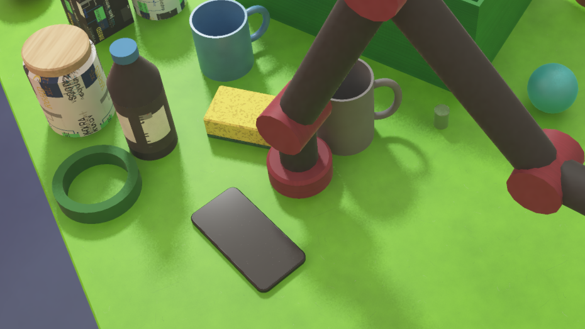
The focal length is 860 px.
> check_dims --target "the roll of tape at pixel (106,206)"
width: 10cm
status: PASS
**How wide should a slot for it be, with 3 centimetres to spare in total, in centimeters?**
13

